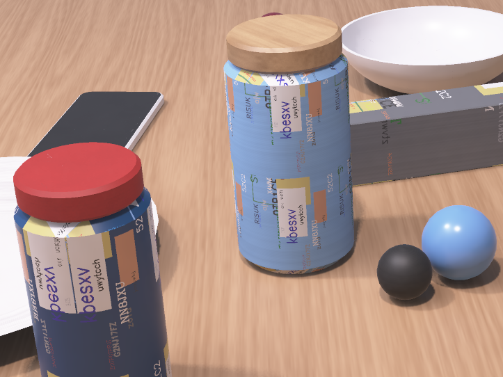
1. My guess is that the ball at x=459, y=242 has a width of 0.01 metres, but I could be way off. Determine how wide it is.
Something like 0.04 metres.
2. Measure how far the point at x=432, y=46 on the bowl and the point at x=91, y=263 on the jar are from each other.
About 0.558 metres, straight-line.
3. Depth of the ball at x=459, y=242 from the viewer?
Looks like 0.634 metres.
